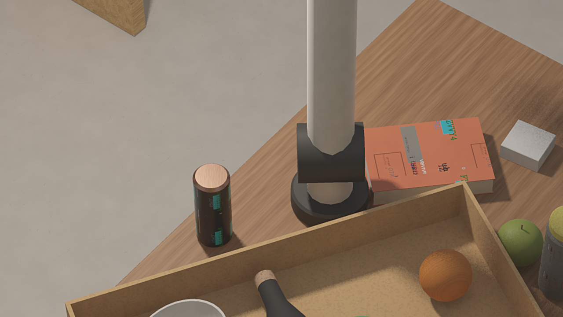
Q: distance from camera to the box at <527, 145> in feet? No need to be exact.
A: 9 feet
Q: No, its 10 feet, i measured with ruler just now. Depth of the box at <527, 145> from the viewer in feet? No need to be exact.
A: 10 feet
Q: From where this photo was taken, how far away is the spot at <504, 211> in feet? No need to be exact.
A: 10 feet
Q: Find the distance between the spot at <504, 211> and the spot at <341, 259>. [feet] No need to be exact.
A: 1 foot
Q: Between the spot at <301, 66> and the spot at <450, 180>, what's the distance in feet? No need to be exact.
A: 4 feet
